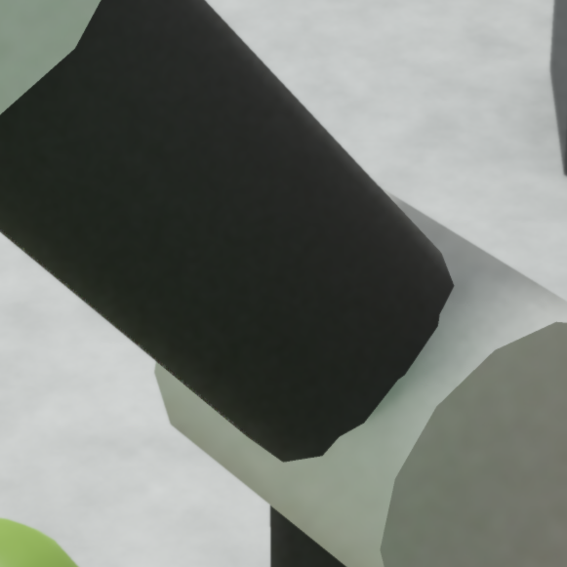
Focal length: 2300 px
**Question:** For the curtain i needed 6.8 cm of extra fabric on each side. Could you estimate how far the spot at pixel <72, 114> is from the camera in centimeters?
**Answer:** Roughly 34.5 cm

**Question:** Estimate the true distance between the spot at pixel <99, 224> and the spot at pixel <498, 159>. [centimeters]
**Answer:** Roughly 191.8 cm

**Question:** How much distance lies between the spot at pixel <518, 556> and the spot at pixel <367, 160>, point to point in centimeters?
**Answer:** Roughly 182.7 cm

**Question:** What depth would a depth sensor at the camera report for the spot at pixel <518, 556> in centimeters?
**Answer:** Roughly 44.5 cm

